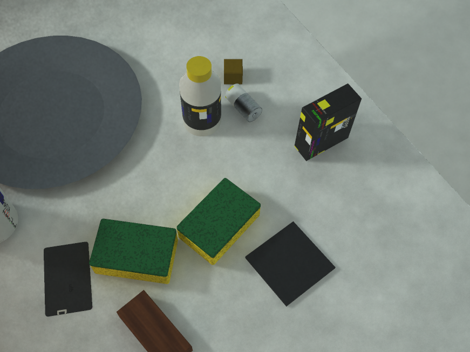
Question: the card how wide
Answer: The card: about 2.1 inches.

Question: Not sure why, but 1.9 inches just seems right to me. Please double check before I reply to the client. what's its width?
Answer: Around 2.1 inches across.

